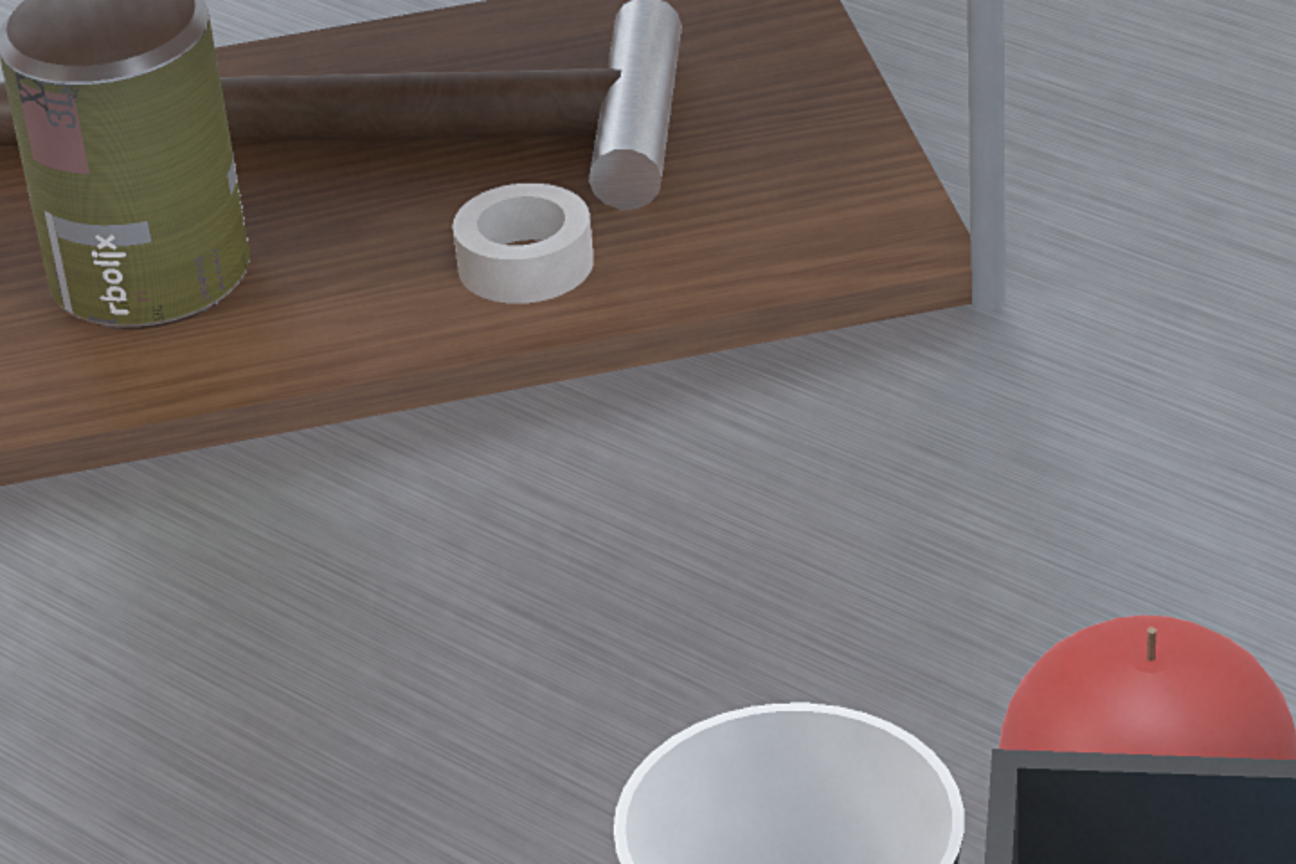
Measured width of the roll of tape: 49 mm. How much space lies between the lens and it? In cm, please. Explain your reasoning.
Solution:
Actual size = 4.9 cm, as given
Endpoints: (455, 249), (591, 236)
Apparent size = √((591 − 455)² + (249 − 236)²) = 137 px
Focal length ≈ 3370 px
Depth = focal length × actual size / apparent size = 3370 × 4.9 / 137 = 120.5 cm
